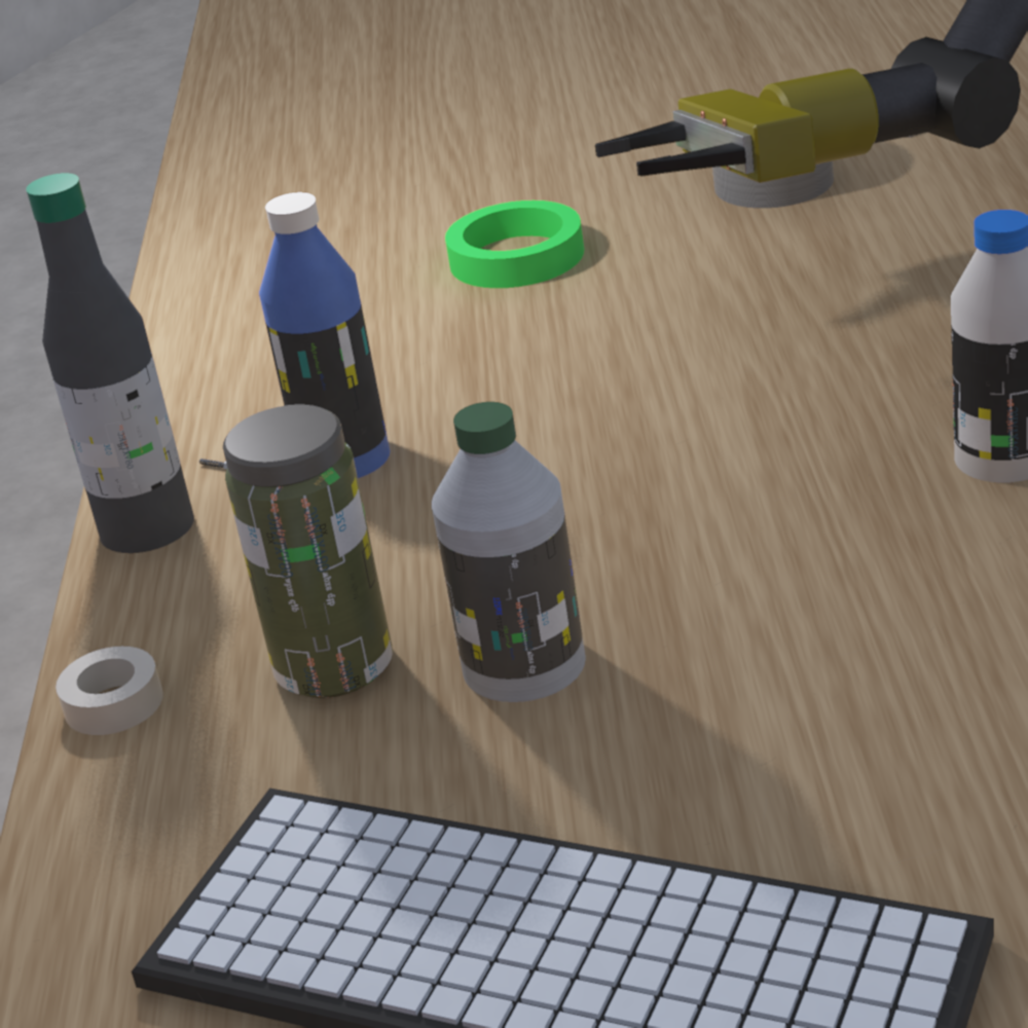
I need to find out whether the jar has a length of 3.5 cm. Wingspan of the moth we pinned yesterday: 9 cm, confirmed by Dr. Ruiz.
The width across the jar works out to 6.5 cm.
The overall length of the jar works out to 15.7 cm.
